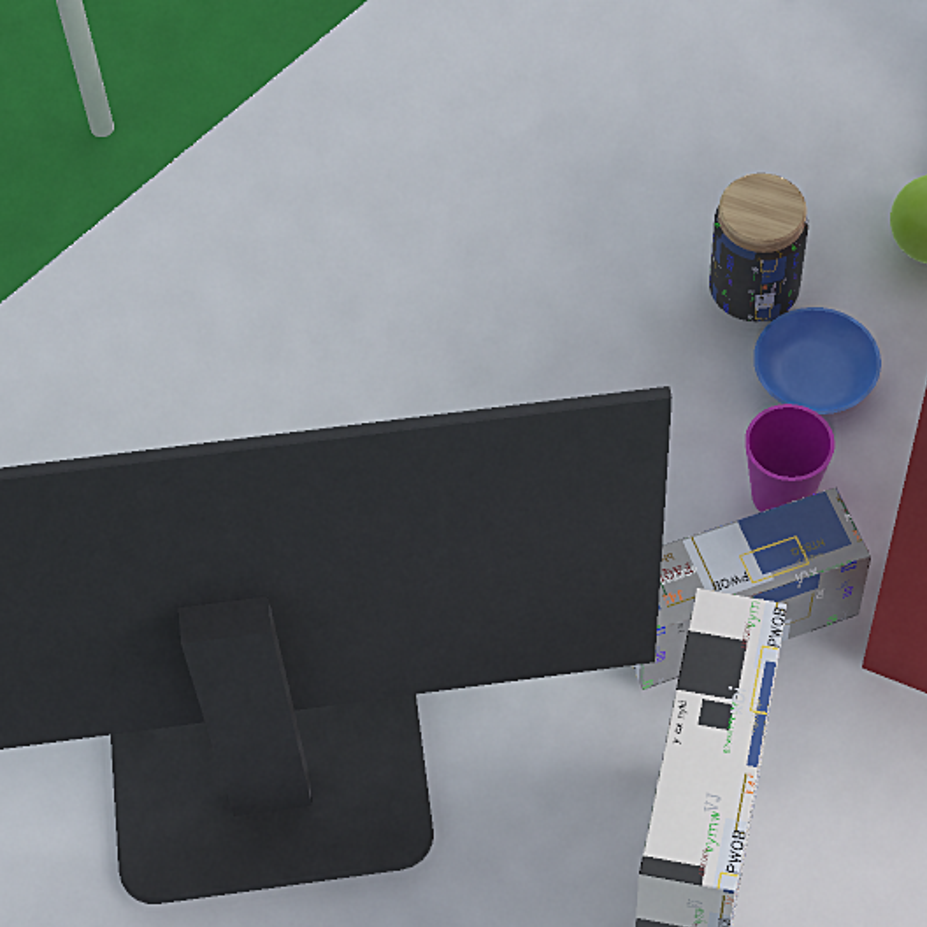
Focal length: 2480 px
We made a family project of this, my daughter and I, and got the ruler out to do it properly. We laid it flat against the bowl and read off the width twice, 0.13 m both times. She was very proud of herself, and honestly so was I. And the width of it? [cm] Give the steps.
Actual span = 13.0 cm (given)
No estimate is needed, so the answer is 13.0 cm.
